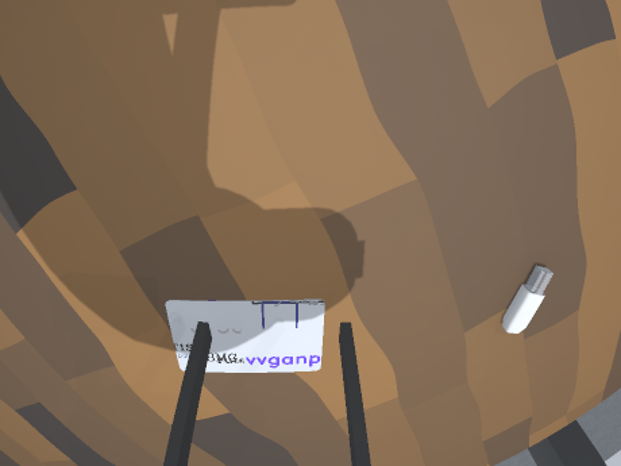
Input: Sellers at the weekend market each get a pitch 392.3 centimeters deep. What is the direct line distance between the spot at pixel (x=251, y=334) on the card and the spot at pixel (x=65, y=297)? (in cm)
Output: 11.2 centimeters
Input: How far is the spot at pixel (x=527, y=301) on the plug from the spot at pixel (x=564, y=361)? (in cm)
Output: 11.9 centimeters
